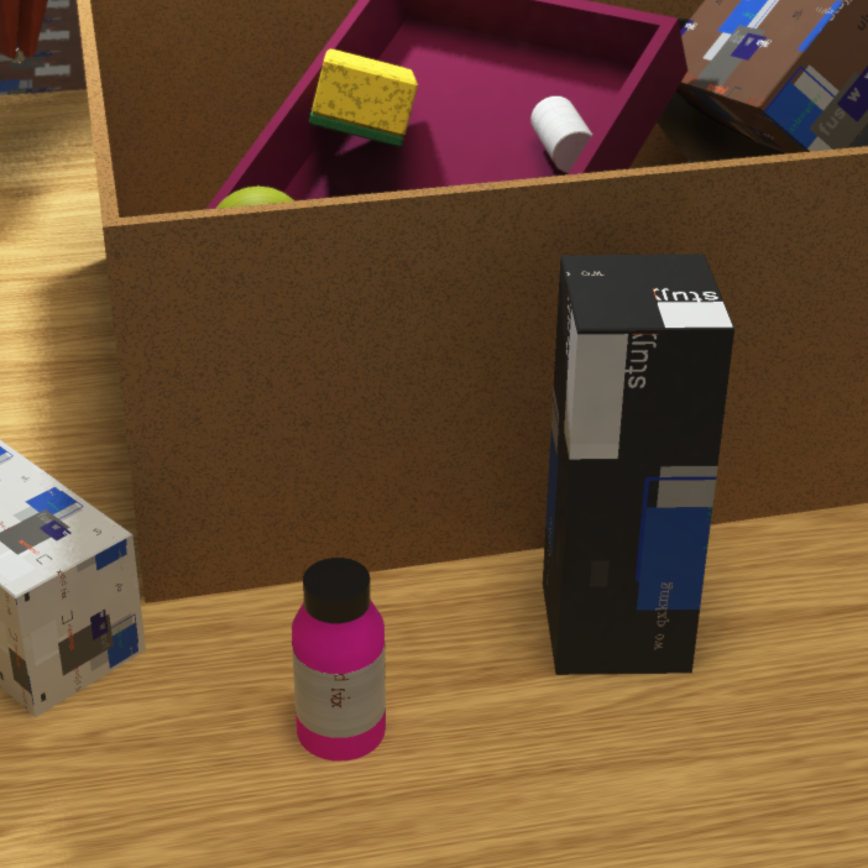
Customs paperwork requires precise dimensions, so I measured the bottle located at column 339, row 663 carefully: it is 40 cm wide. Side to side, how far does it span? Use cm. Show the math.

40 cm can't be right, so I'll go by the picture.
Distance from the camera ≈ 69.5 cm
Edge pixels: (293, 660), (384, 658)
Span in pixels = √((384 − 293)² + (660 − 658)²) = 91 px
Focal length ≈ 1550 px
Physical span = distance from the camera × span in pixels ÷ focal length = 69.5 × 91 ÷ 1550 = 4.1 cm
